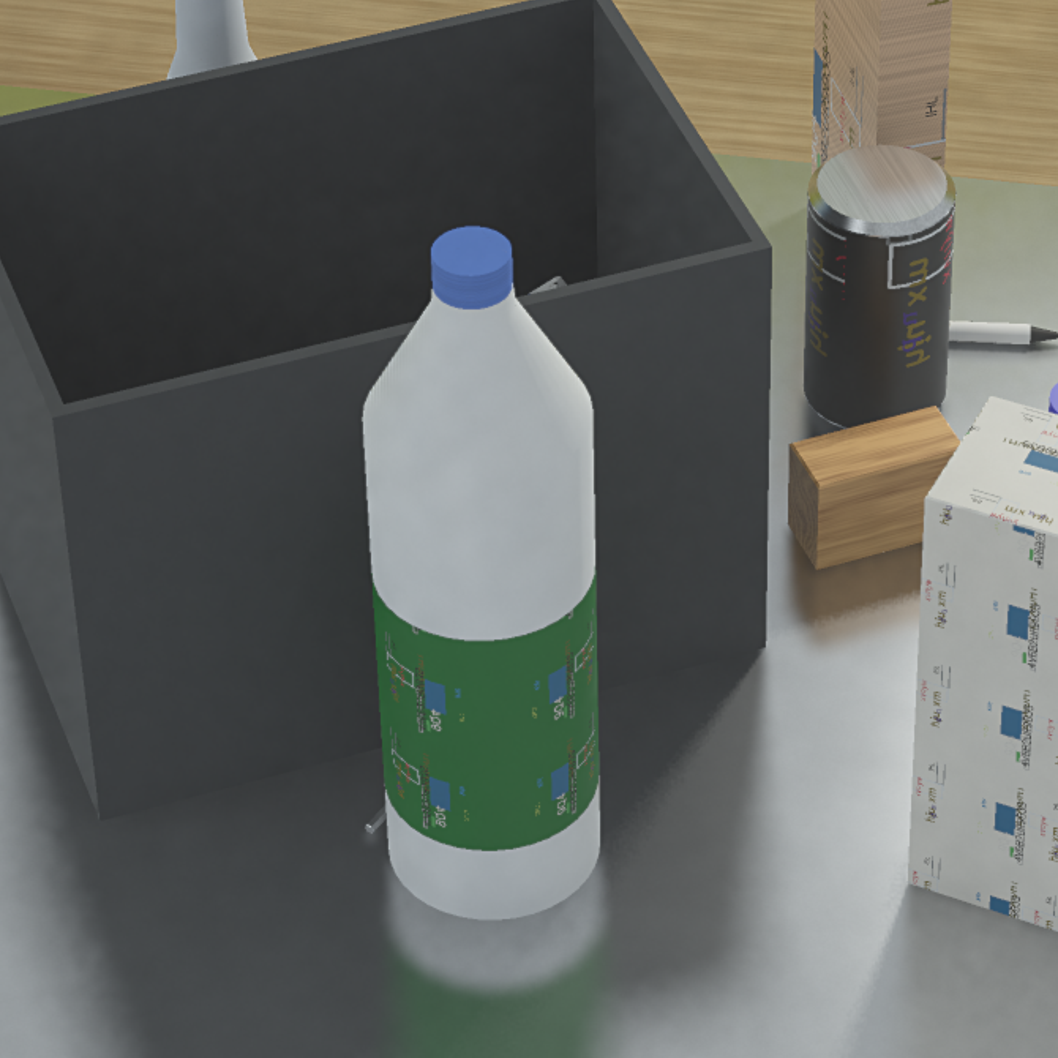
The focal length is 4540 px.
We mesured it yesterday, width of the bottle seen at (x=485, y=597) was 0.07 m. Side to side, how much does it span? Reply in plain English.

Using the given value, 0.07 m.

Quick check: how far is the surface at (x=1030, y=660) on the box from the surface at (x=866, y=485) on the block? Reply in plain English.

It comes to 0.2 m.

